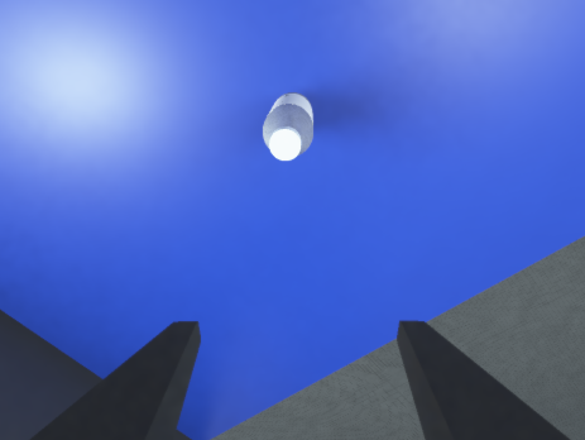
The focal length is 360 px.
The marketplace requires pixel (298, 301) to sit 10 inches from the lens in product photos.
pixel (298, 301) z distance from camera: 25.3 inches
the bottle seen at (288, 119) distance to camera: 14.2 inches
